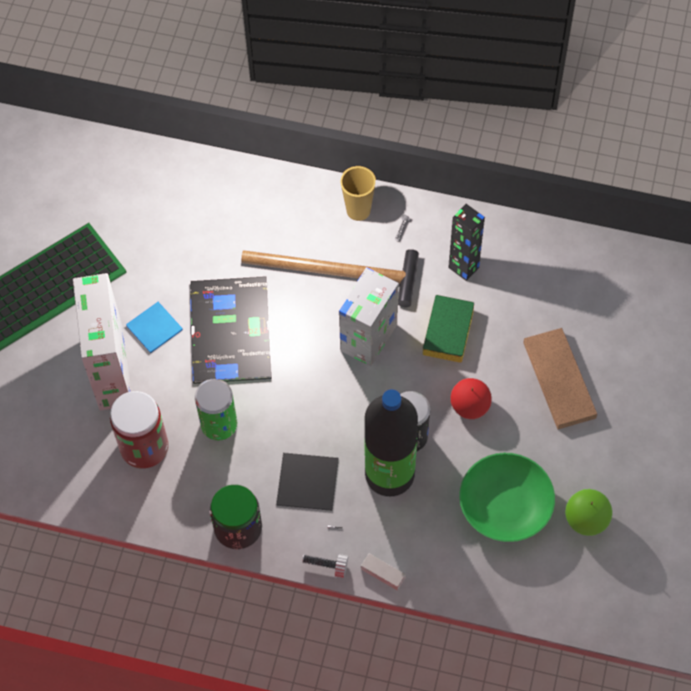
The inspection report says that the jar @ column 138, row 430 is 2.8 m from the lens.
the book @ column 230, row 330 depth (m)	3.04
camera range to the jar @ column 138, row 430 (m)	2.8
